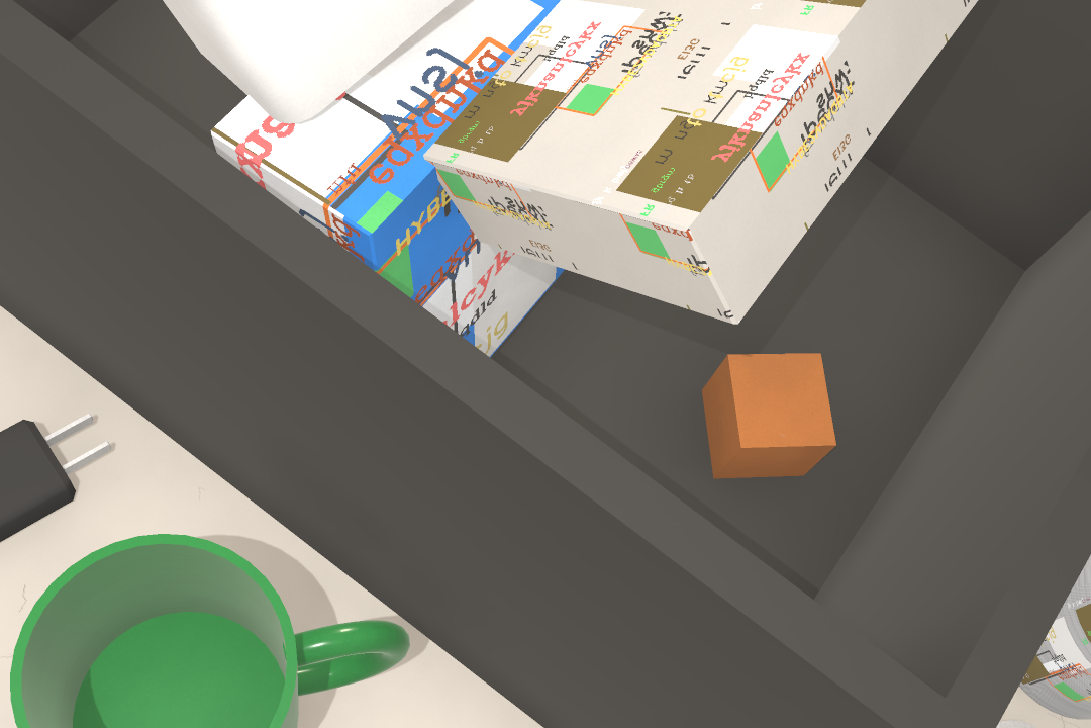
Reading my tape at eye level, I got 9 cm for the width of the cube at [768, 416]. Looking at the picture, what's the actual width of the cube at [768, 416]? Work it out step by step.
True size = 9.0 cm (from the question)
No estimate is needed, so the answer is 9.0 cm.
